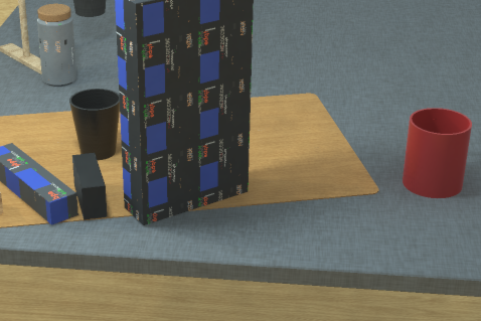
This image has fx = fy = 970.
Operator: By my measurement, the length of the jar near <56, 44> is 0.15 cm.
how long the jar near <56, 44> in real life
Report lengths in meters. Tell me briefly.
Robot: Roughly 0.15 metres. The 0.15 cm figure must have the wrong number or unit.
